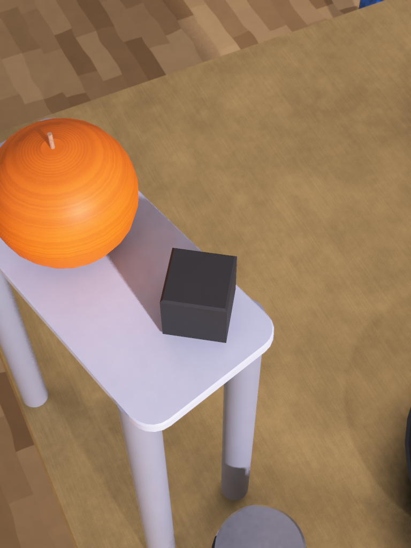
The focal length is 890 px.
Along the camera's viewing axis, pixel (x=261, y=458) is 74 cm out.
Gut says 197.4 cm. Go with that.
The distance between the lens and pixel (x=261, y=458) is 74 cm.
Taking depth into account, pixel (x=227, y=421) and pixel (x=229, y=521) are 7.1 cm apart.
